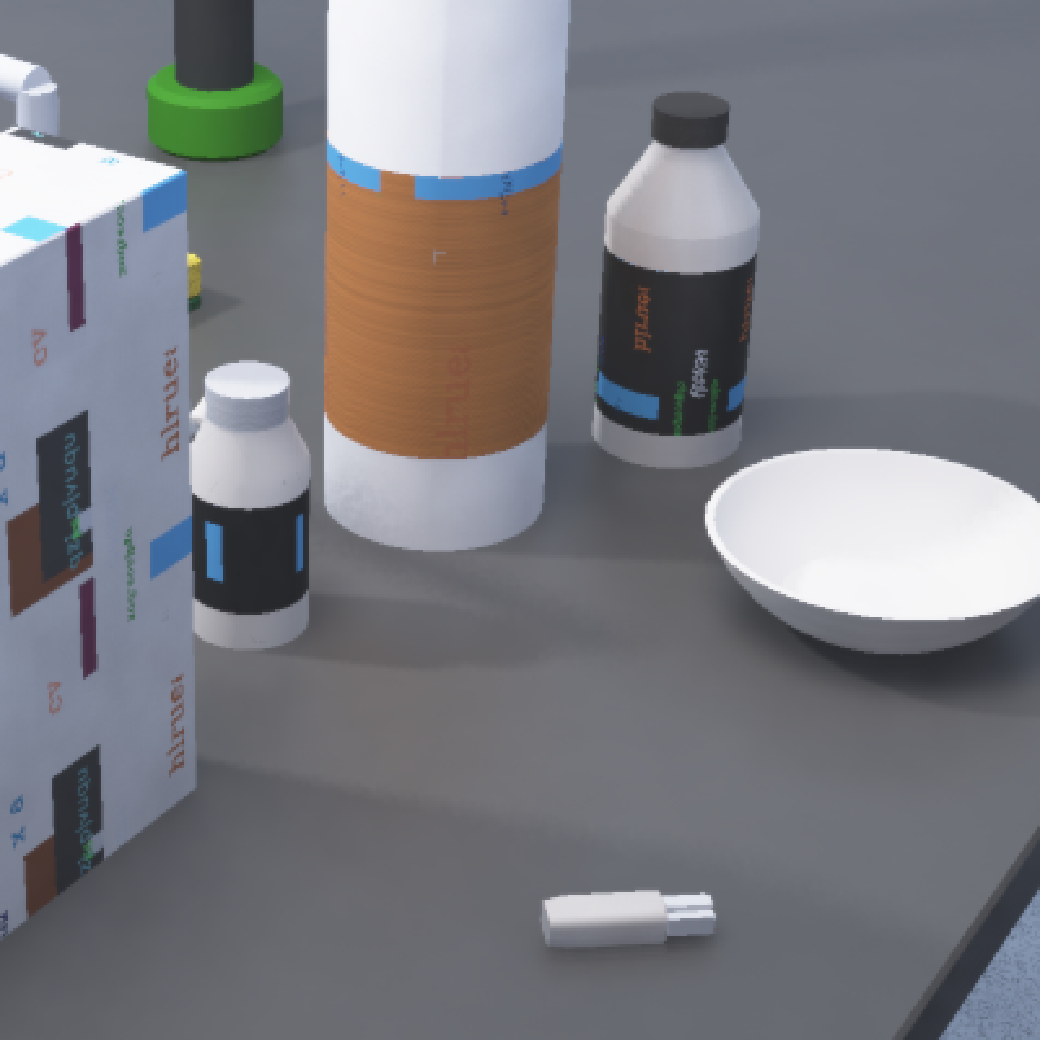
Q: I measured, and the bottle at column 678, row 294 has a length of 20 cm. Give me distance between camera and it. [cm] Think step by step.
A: Real size = 20.0 cm, as given
Endpoints: (662, 468), (693, 93)
Size in the image = sqrt((693 - 662)**2 + (468 - 93)**2) = 376 px
Focal length ~ 2700 px
Distance from the camera = focal length * real size / size in the image = 2700 * 20.0 / 376 = 143.6 cm
